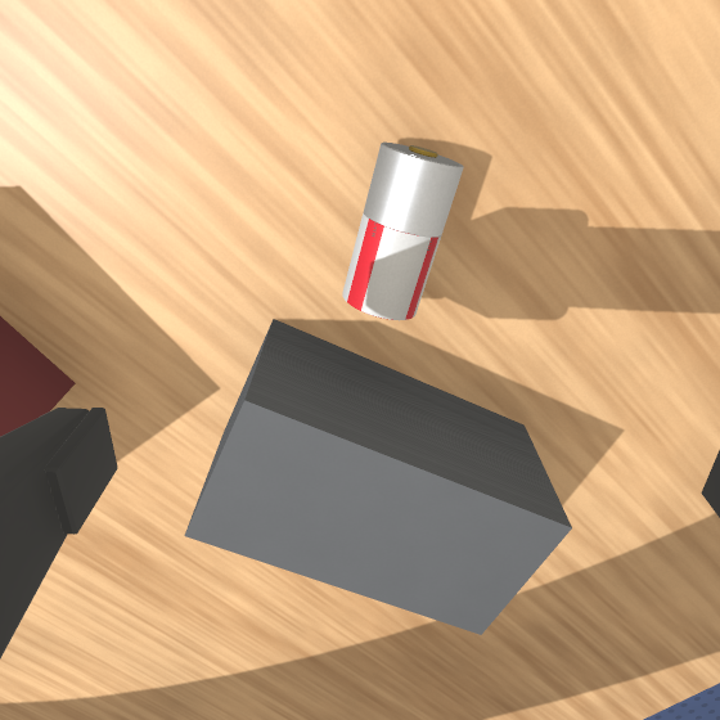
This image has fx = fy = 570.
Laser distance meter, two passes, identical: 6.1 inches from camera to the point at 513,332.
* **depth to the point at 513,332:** 6.1 inches
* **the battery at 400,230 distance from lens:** 4.9 inches
